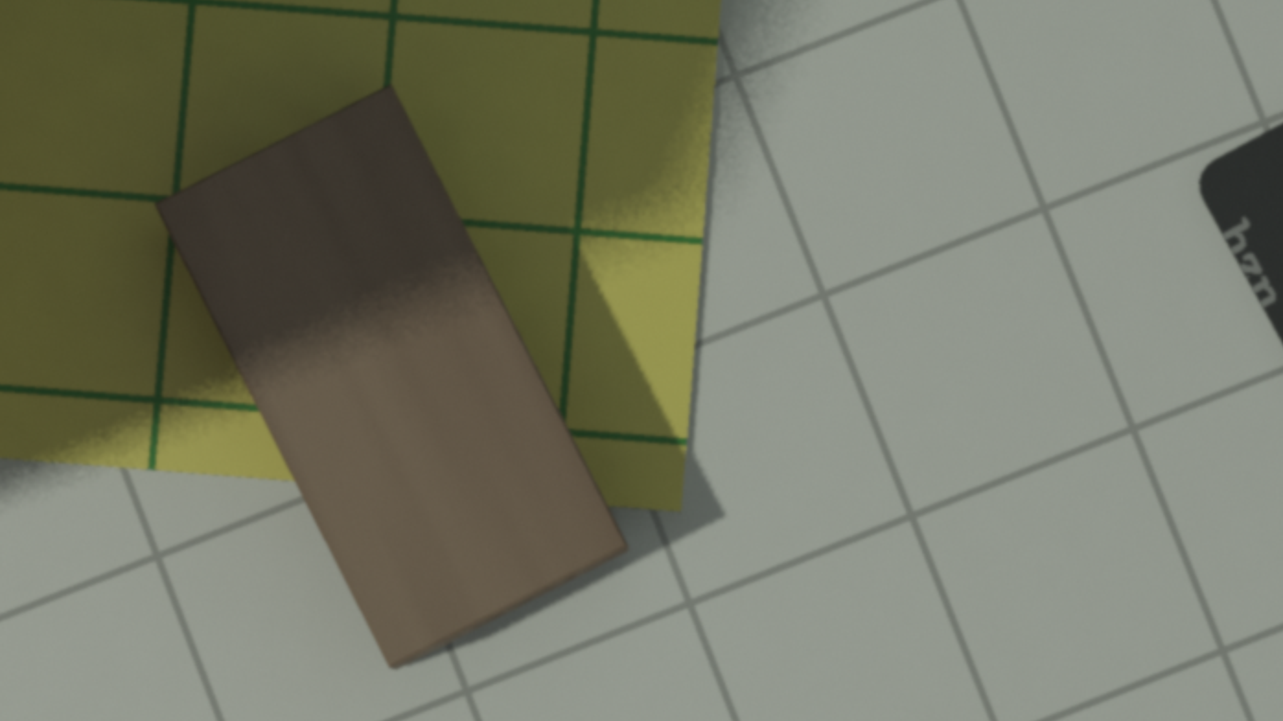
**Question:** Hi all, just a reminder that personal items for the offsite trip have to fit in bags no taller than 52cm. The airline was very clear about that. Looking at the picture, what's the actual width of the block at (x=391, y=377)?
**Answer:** 2.9cm

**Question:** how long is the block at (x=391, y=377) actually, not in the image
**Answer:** 5.6cm

